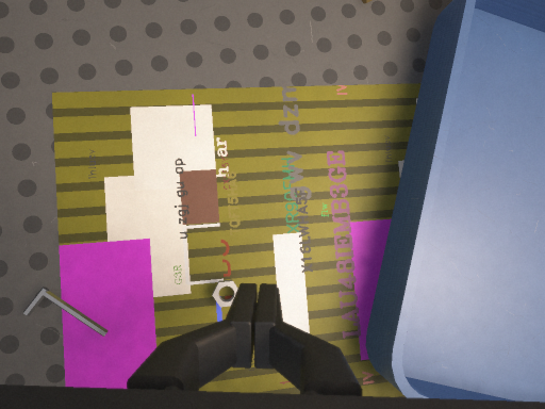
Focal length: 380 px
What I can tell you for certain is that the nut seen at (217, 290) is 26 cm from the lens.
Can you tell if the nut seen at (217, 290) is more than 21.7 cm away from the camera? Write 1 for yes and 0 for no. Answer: 1
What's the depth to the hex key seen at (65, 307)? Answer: Seen from the camera, the hex key seen at (65, 307) lies at a depth of 25 cm.
